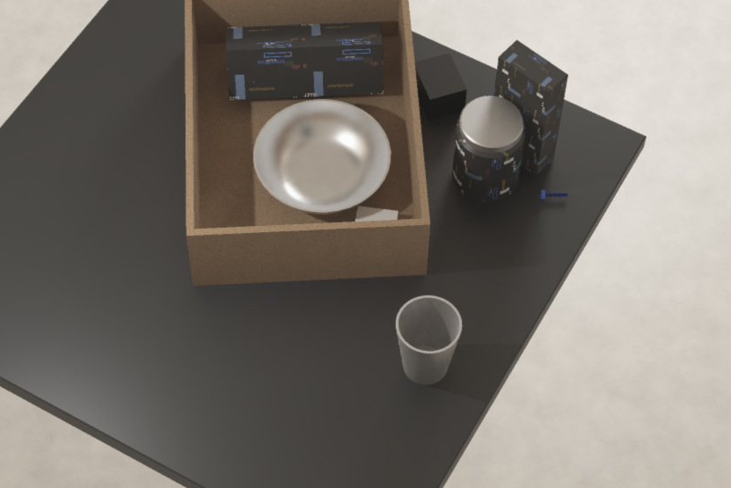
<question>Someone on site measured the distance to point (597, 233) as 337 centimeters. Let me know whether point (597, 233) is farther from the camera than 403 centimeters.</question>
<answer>Nope</answer>
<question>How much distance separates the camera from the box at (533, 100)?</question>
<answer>226 centimeters</answer>
